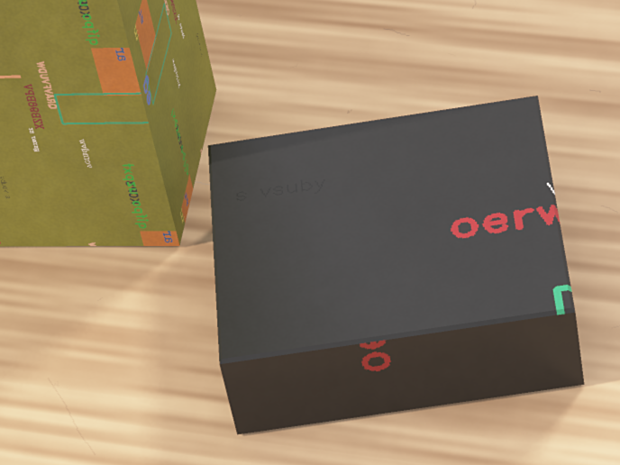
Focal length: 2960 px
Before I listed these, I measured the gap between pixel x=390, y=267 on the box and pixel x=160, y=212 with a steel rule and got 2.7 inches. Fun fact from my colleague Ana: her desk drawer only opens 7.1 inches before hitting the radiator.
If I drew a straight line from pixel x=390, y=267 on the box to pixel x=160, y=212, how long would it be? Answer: 2.7 inches
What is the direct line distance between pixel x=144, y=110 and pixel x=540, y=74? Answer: about 4.3 inches
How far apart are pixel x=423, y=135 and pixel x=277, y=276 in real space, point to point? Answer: about 2.1 inches
